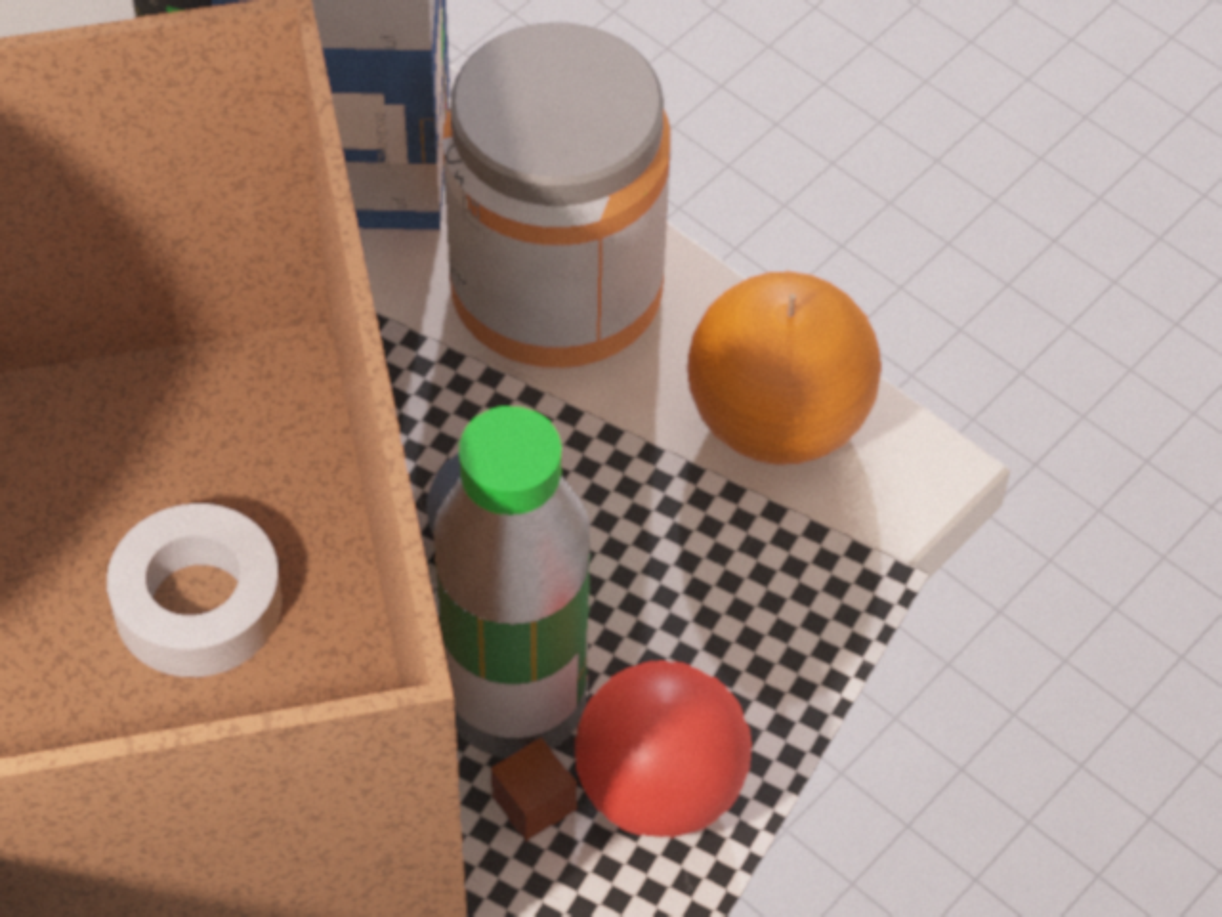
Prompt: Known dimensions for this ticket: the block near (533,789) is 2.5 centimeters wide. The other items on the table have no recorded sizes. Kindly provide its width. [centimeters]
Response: 2.5

